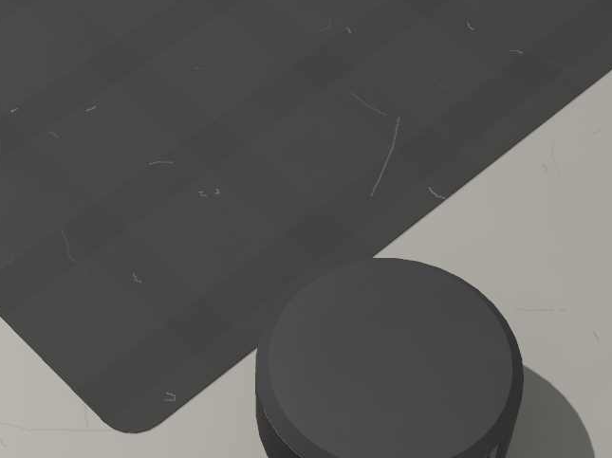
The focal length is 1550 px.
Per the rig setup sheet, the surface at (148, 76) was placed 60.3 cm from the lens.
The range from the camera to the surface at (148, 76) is 60.3 cm.
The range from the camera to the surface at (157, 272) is 54.8 cm.
